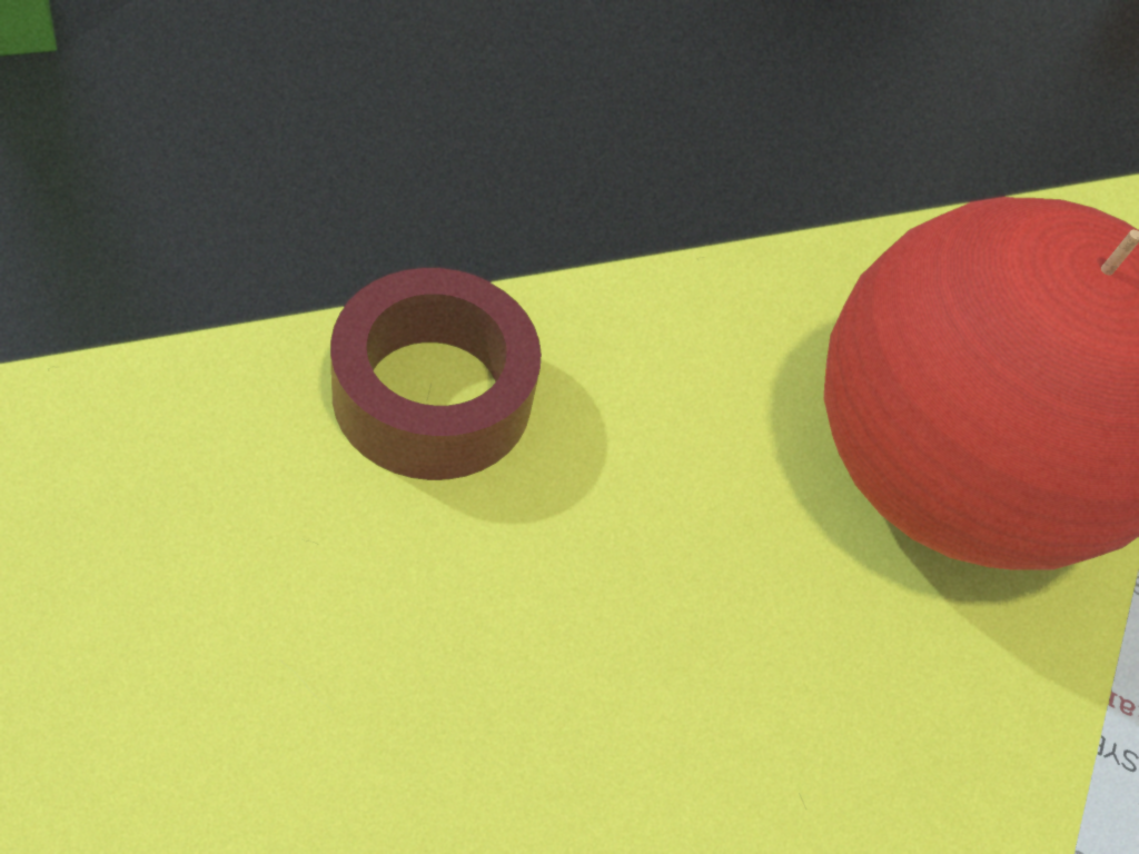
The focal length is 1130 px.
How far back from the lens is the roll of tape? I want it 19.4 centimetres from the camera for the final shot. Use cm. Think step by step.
Real size ~ 4.6 cm
Edges: (332, 374), (538, 374)
Size in the image = 538 - 332 = 206 px
Distance from the camera = focal length * real size / size in the image = 1130 * 4.6 / 206 = 25.2 cm
